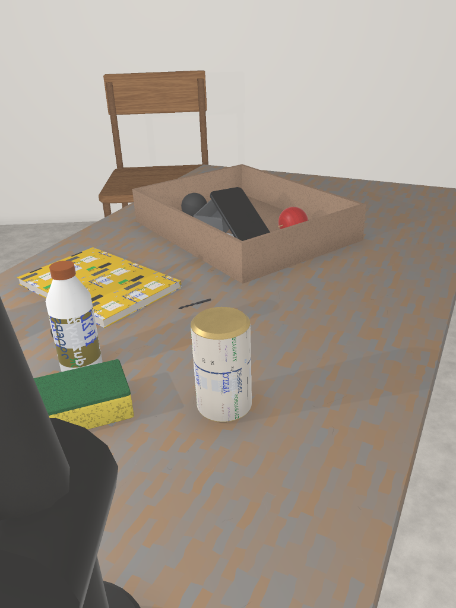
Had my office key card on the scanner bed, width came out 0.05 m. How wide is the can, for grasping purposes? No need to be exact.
Close to 0.06 m.

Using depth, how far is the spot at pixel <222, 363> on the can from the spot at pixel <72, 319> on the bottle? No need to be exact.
It comes to 0.22 m.

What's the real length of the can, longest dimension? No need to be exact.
About 0.13 m.

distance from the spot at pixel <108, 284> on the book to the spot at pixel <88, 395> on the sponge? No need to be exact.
I'd say 0.34 m.

